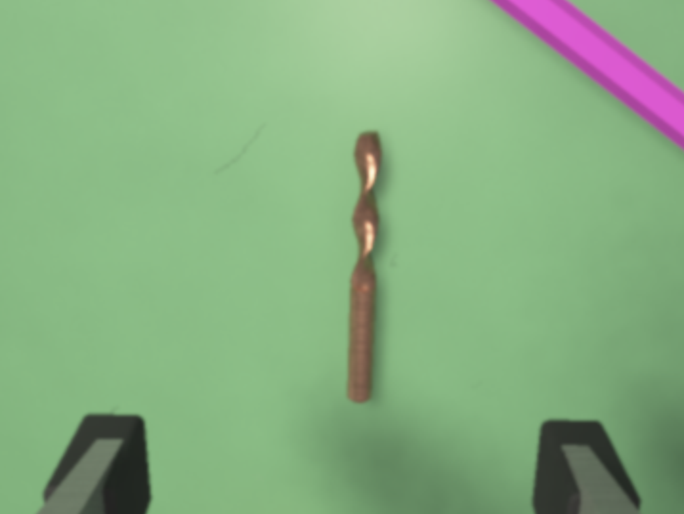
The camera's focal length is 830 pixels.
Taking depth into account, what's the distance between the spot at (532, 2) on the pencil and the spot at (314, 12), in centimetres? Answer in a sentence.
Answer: The Euclidean distance from the spot at (532, 2) on the pencil to the spot at (314, 12) measures 4.3 cm.
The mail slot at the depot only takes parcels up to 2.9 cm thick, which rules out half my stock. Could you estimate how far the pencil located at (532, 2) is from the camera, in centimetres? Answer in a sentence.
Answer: The distance from the camera to the pencil located at (532, 2) is 15.8 cm.
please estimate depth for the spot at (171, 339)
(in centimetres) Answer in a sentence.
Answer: The camera is separated from the spot at (171, 339) by 19.8 cm.
